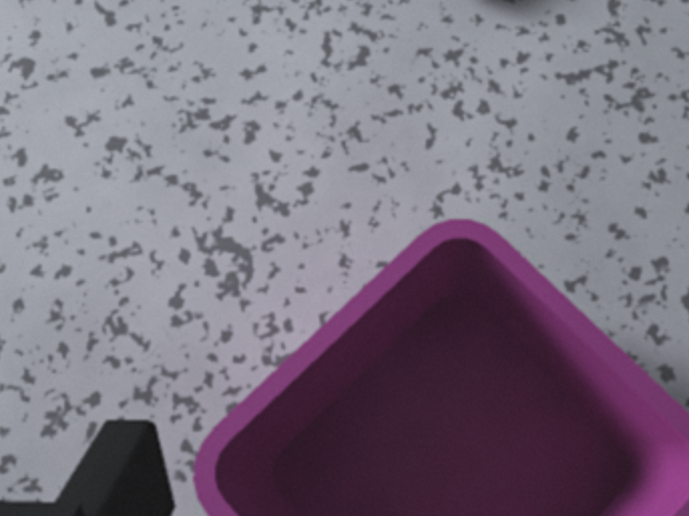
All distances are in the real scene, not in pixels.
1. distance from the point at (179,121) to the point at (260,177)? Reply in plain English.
Somewhere around 4.9 cm.
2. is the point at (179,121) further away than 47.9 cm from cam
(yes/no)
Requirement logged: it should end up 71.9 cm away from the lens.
No.
